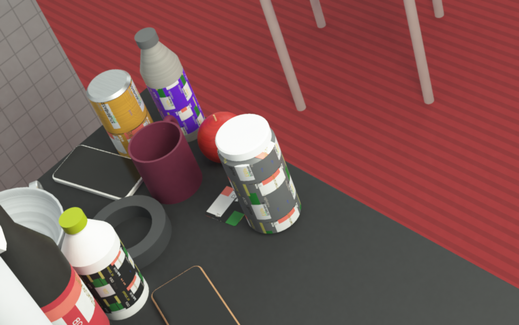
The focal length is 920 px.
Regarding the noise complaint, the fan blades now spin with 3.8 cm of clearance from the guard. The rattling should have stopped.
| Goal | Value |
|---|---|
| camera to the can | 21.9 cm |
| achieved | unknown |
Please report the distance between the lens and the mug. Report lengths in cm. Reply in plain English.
Somewhere near 121.1 cm.
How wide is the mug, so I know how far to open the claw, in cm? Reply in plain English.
7.4 cm
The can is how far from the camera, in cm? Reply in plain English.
126.6 cm.
